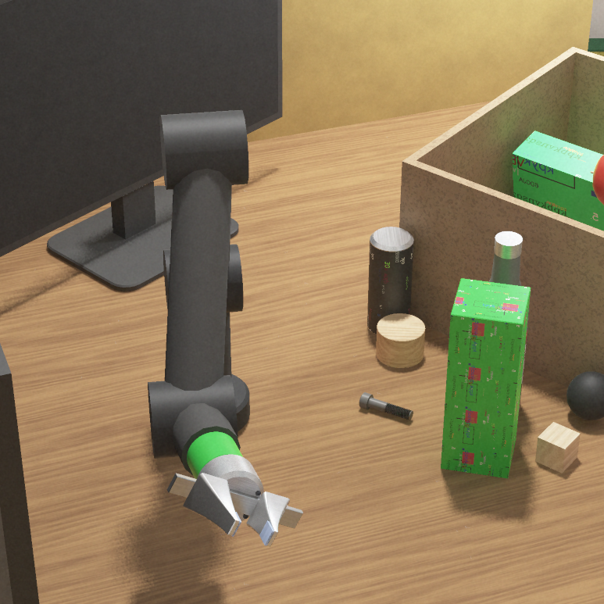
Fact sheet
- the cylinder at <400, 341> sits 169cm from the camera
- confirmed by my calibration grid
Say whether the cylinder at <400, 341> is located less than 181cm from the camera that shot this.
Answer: Yes
